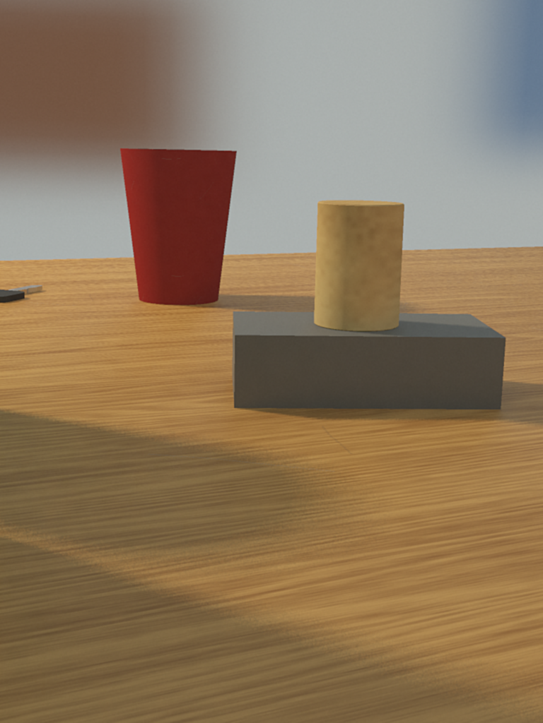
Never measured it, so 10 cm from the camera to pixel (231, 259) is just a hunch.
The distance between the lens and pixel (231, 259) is 78 cm.
